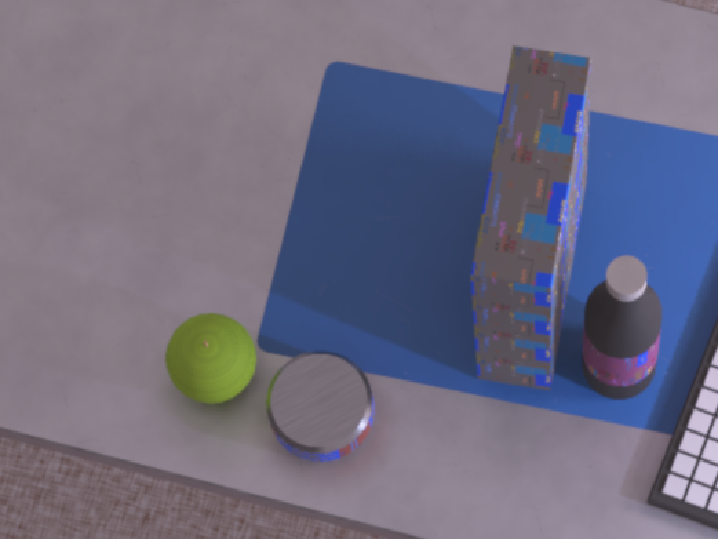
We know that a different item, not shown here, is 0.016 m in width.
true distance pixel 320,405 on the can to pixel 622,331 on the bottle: 0.27 m
